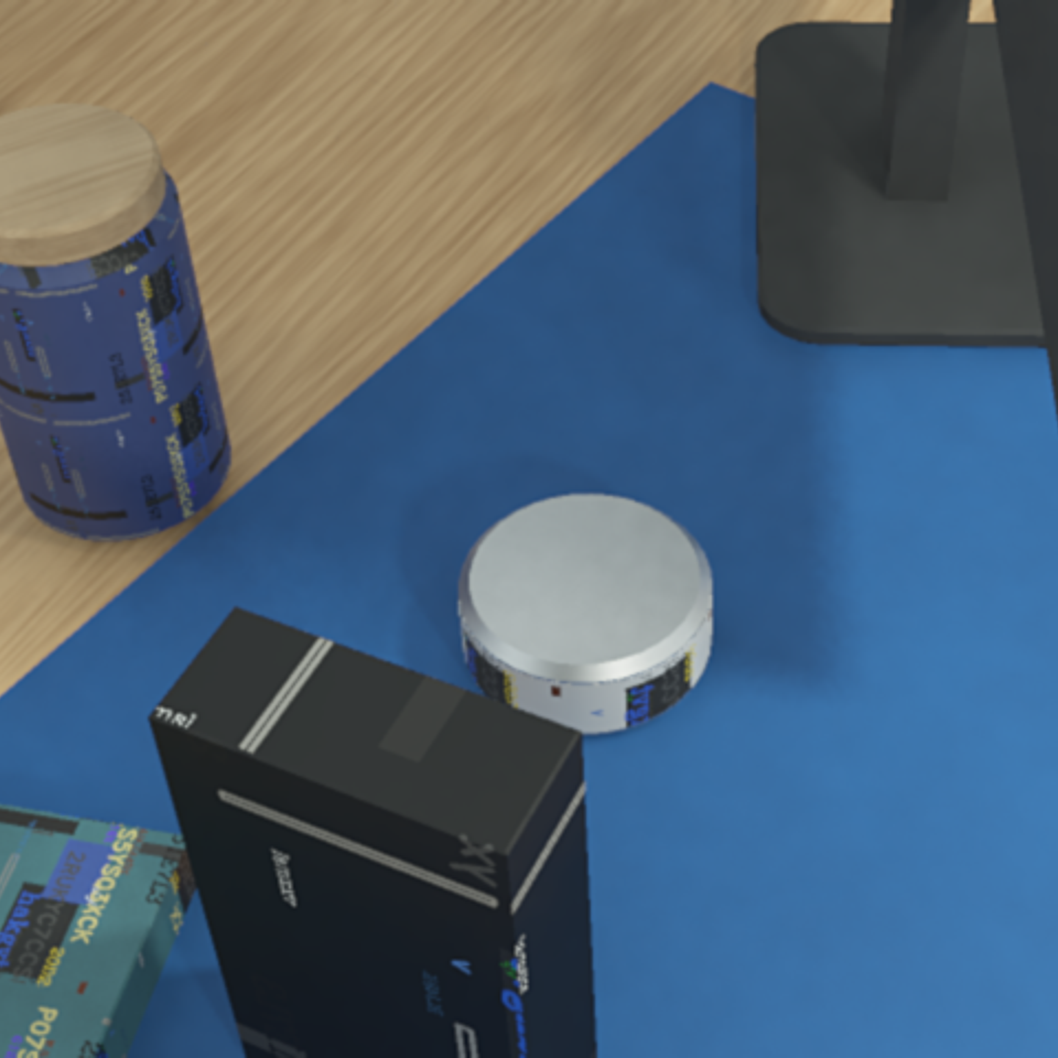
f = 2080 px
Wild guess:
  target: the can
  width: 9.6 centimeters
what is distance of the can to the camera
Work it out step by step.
Actual span ≈ 8.2 cm
Edge pixels: (461, 613), (710, 613)
Span in pixels = 710 - 461 = 249 px
Distance from the camera = focal length × actual span / span in pixels = 2080 × 8.2 / 249 = 68.5 cm
